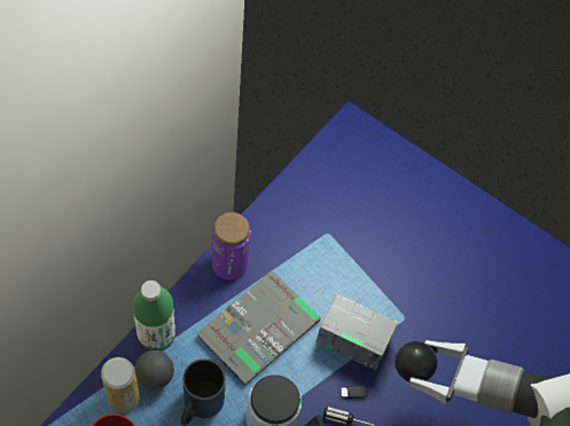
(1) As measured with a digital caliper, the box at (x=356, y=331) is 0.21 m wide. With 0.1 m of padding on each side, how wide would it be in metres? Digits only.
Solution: 0.41
